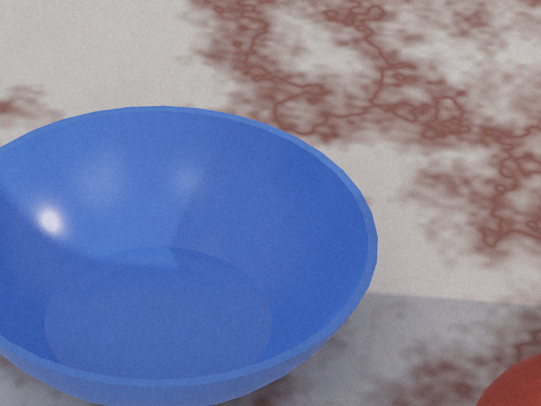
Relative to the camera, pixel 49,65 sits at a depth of 0.712 m.
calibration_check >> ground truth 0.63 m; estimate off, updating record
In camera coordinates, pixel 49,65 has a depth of 0.63 m.
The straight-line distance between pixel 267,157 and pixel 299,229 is 0.024 m.
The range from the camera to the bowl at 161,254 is 0.549 m.
